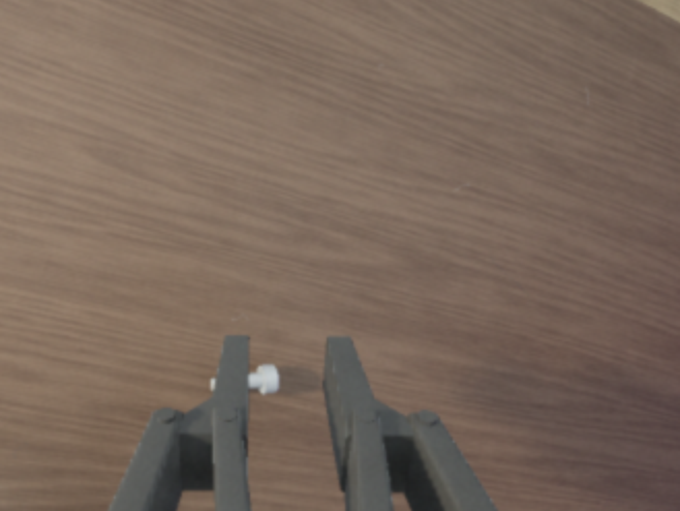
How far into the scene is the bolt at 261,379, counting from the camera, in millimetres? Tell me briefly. Its depth is about 228 millimeters.
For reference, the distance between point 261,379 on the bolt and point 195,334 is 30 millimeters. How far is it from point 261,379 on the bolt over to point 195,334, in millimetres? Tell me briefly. 30 millimeters
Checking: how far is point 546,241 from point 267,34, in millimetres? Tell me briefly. Straight line: 159 millimeters.
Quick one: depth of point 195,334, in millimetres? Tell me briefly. 207 millimeters from the camera.
